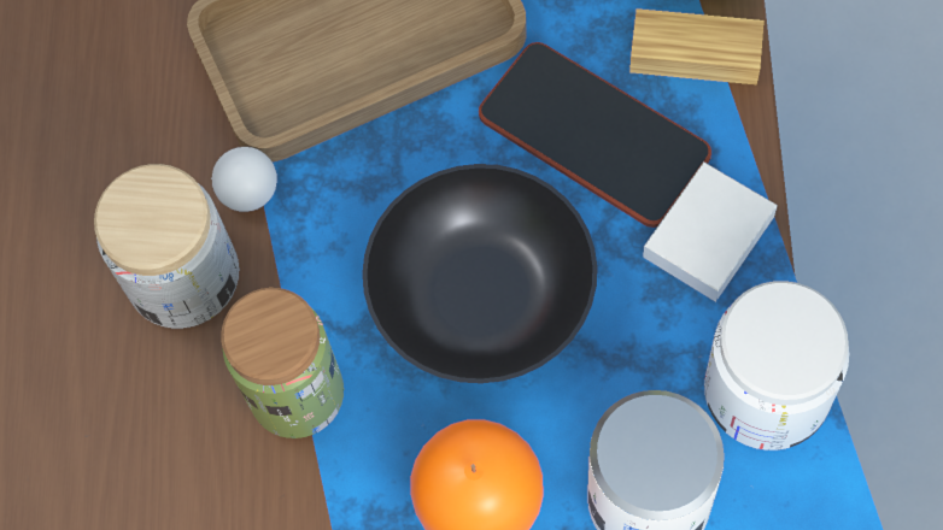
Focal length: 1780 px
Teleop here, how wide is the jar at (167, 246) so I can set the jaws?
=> 2.8 inches
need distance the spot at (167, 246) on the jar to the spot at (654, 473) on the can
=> 12.5 inches
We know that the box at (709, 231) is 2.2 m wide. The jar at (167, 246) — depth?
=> 41.9 inches
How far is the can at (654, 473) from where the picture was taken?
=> 38.5 inches
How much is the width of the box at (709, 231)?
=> 2.2 m can't be right. It looks like about 2.2 inches.
